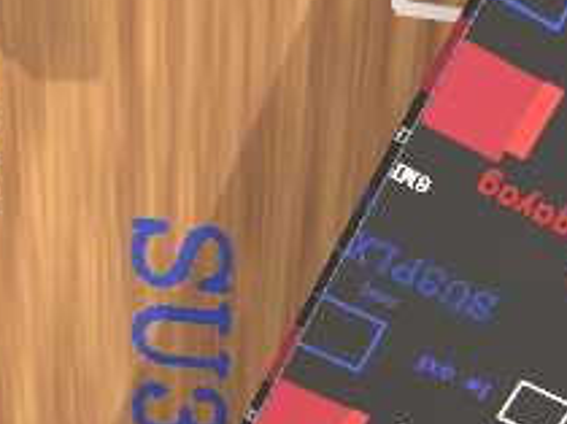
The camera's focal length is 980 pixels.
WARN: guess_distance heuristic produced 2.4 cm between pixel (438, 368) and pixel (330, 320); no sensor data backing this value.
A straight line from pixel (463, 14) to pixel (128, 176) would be 5.3 cm long.
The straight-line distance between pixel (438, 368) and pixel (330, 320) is 1.6 cm.
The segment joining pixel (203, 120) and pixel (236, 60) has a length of 1 cm.
